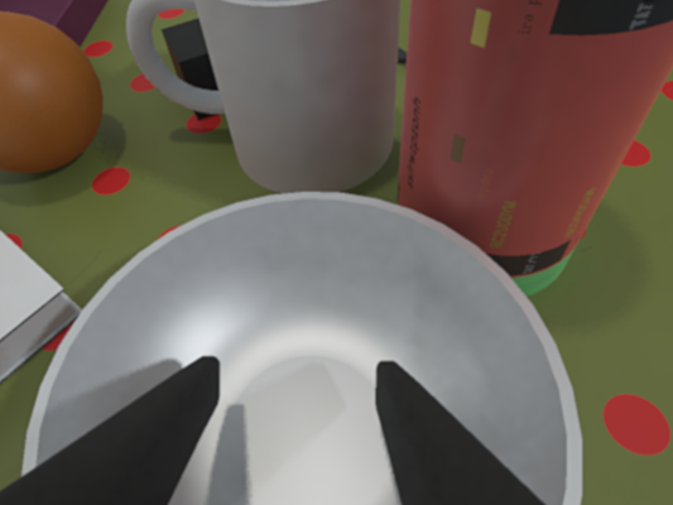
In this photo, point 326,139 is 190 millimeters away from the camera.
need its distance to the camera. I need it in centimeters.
19cm
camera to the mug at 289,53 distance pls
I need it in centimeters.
approx. 16cm
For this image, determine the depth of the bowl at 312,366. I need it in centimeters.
approx. 16.4cm
